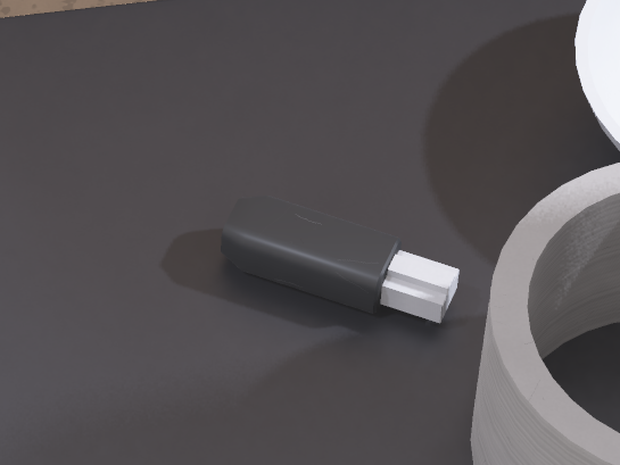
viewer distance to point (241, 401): 31.7in.
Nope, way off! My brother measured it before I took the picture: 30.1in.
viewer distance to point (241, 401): 30.1in.
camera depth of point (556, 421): 27.9in.
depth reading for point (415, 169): 31.9in.
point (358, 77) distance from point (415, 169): 1.2in.
